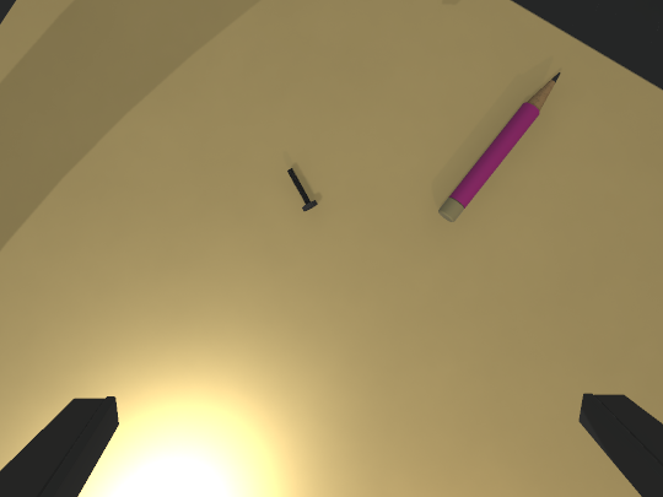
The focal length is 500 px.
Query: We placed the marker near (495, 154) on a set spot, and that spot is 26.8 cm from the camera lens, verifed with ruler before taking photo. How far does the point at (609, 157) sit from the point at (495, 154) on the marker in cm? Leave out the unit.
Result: 6.6
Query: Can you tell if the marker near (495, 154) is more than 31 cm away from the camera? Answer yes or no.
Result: no
